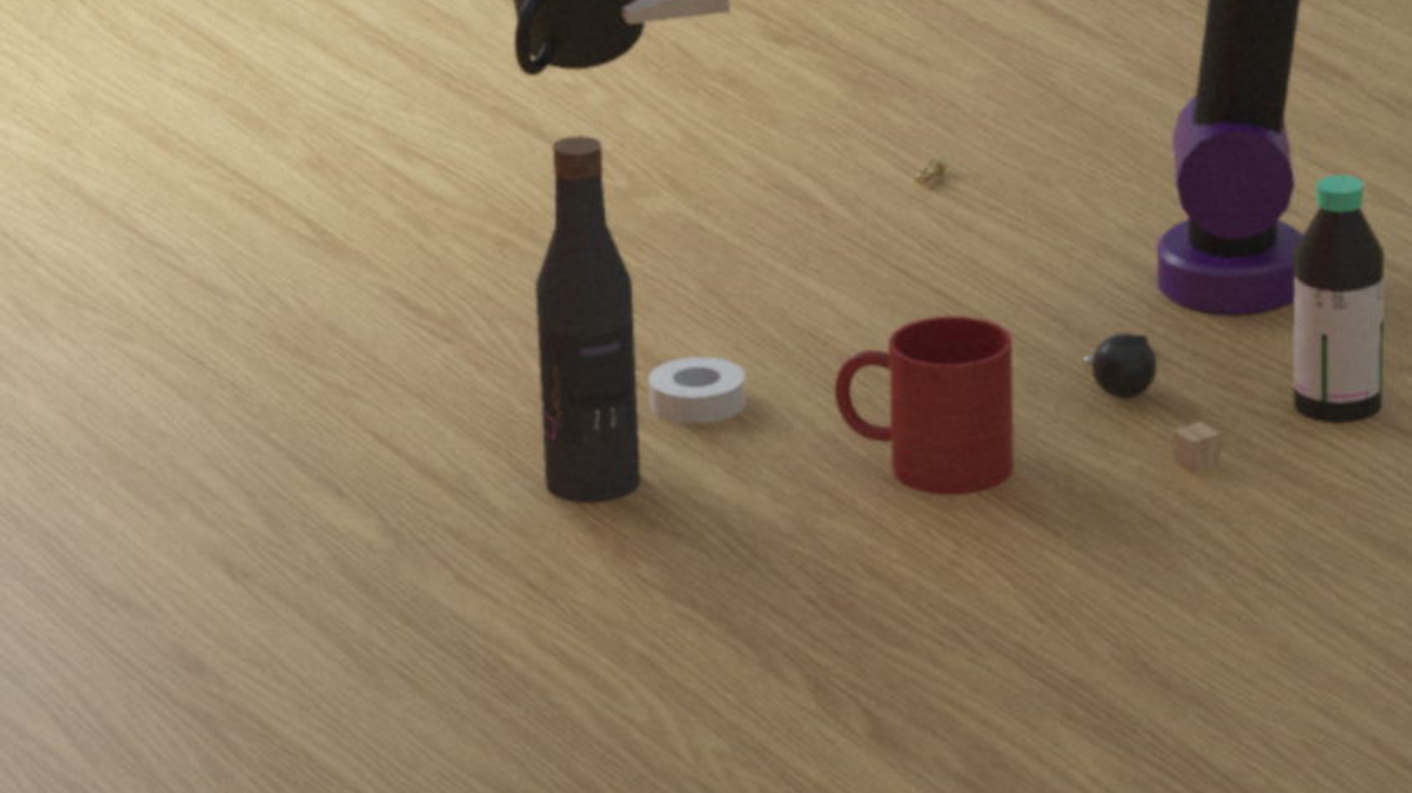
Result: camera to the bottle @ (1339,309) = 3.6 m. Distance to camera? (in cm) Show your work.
Depth ≈ 360.0 cm, as given
So the depth is 360.0 cm.
